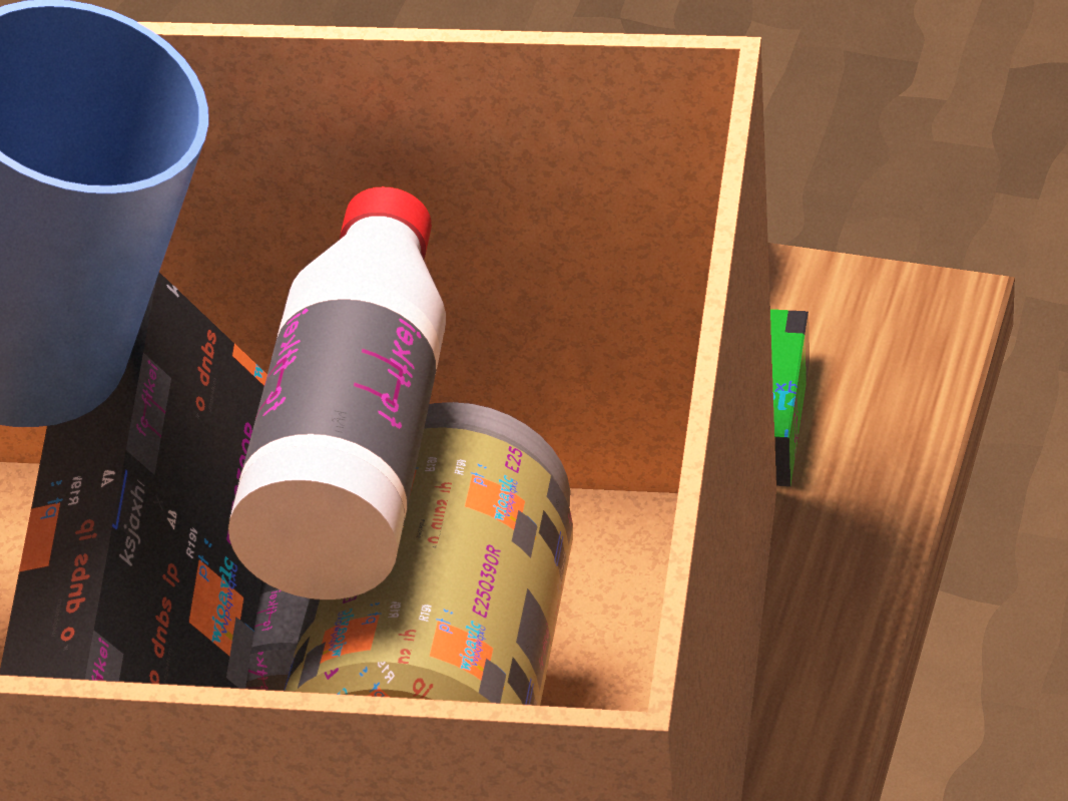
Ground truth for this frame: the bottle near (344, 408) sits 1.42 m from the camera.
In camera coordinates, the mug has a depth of 1.4 m.
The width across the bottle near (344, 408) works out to 0.07 m.
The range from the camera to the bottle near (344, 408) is 1.42 m.
